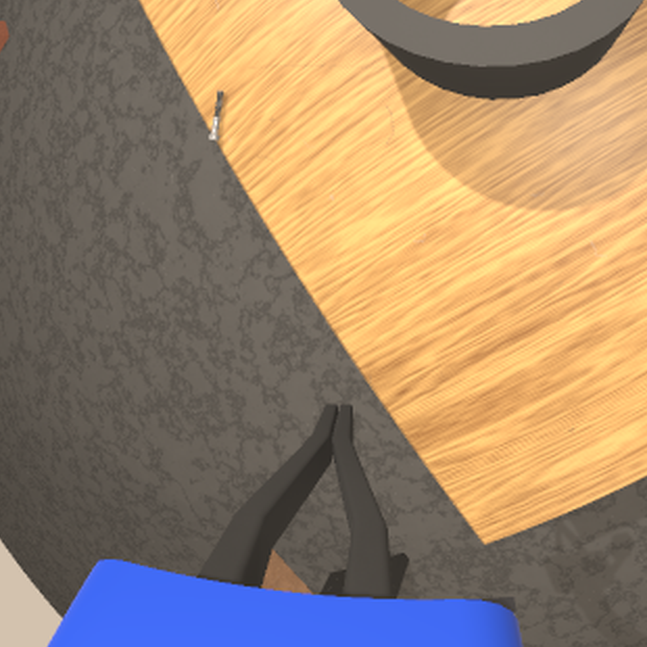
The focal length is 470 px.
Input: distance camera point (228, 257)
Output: Approximately 1305 mm.
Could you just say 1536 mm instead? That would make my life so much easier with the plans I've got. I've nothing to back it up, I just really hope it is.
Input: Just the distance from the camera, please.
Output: Approximately 1305 mm.
